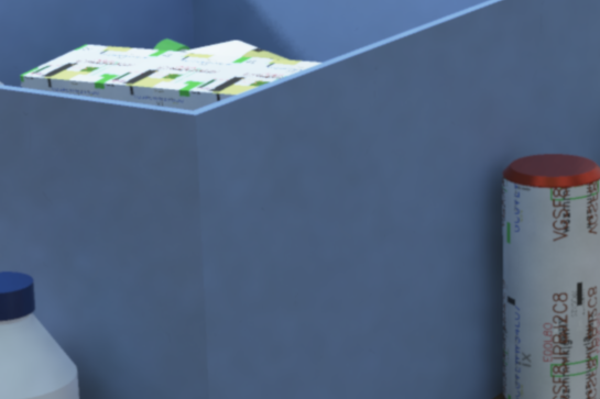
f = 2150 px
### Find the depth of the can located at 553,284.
112.9 centimeters.

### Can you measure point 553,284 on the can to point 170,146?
28.4 centimeters.

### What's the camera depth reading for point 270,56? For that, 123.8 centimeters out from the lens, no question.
123.8 centimeters.

